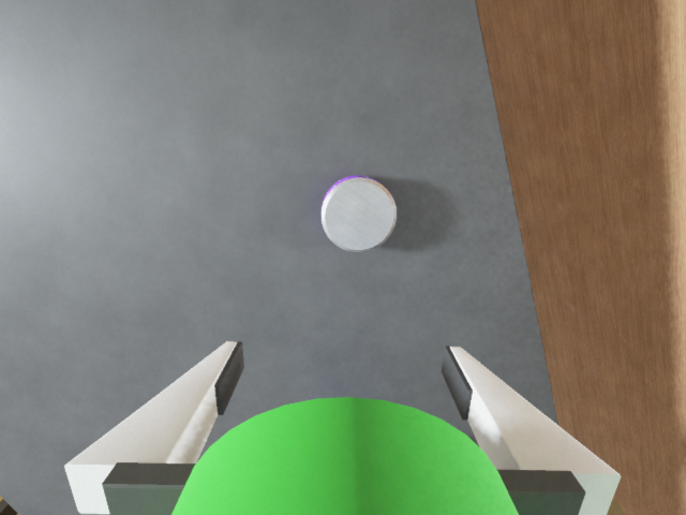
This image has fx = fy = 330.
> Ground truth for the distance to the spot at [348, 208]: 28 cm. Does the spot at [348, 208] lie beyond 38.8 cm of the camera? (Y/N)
N.
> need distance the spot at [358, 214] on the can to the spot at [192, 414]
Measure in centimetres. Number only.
22.7
